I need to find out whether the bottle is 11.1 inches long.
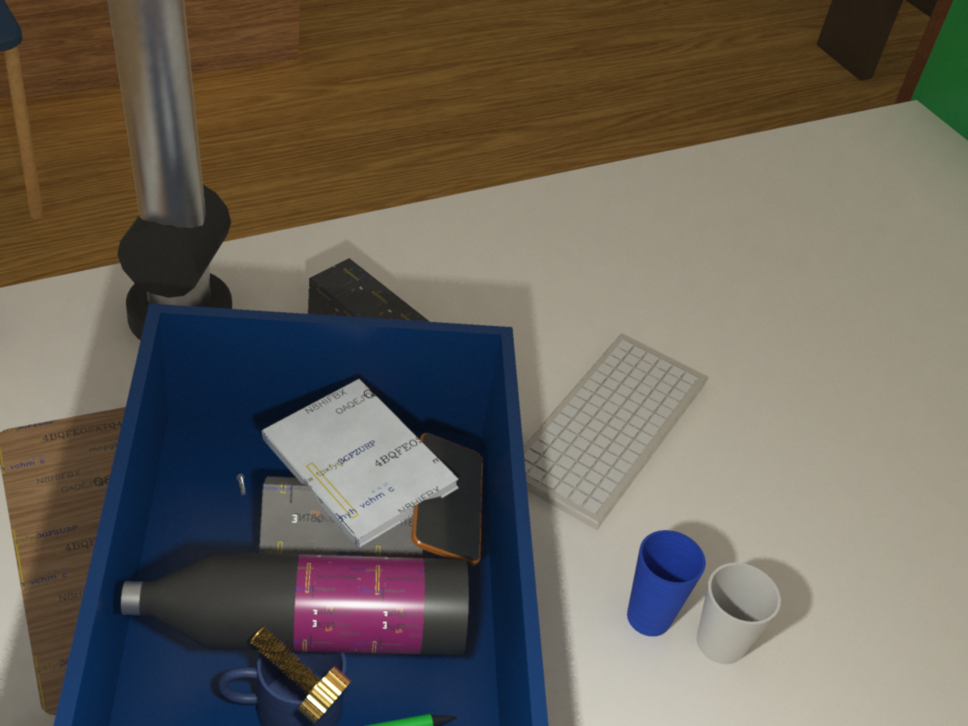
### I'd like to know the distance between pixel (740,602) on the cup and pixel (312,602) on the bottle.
18.8 inches

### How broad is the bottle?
3.4 inches

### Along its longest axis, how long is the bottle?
12.3 inches

